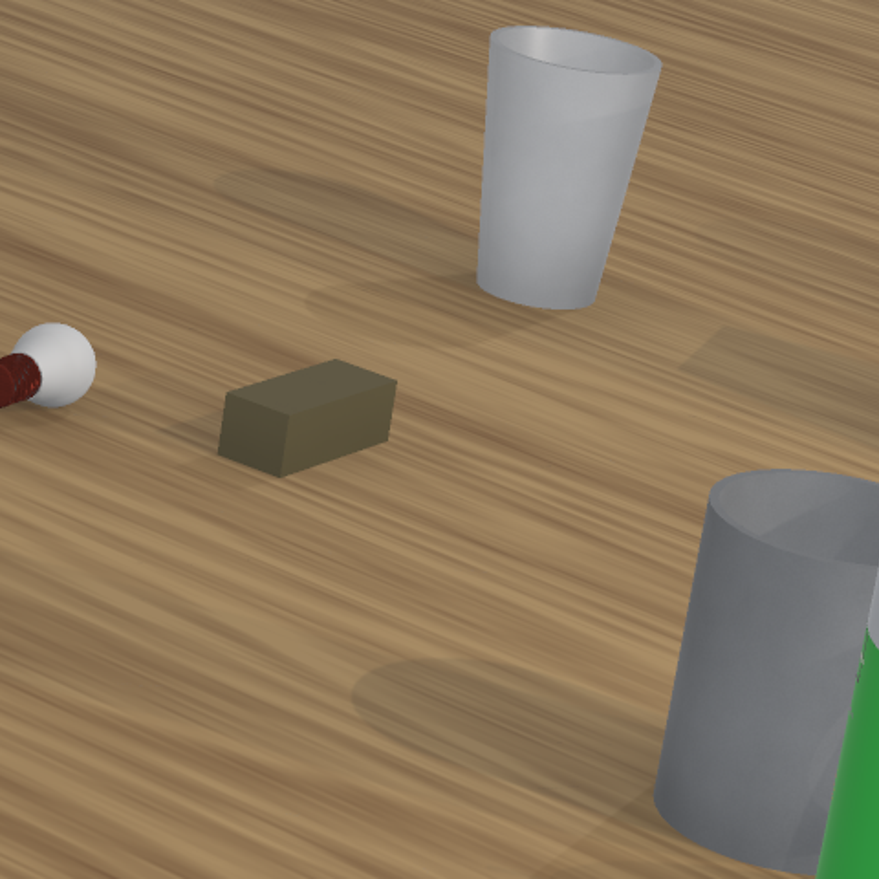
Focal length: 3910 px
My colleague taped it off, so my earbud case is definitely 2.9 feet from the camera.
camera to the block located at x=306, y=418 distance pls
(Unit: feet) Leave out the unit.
4.5
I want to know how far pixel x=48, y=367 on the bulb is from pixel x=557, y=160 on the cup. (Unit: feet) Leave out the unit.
0.9
